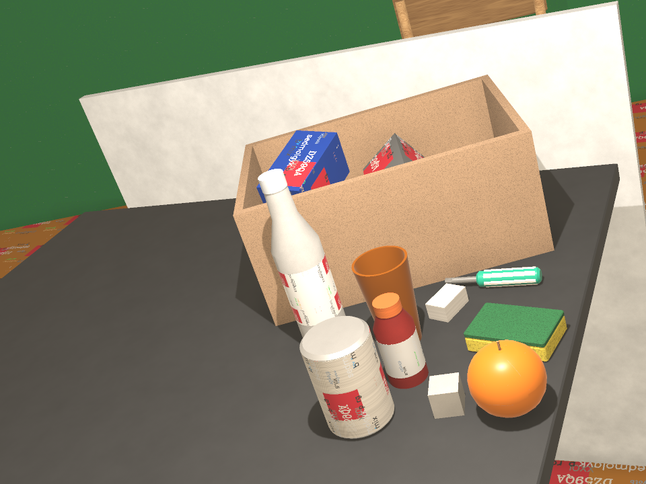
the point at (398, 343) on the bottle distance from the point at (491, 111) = 473 millimetres
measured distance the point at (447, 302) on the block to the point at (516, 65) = 533 millimetres
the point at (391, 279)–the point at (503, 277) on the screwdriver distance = 175 millimetres
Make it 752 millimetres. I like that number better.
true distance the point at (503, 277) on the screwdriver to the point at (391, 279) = 175 millimetres
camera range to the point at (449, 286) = 1017 millimetres
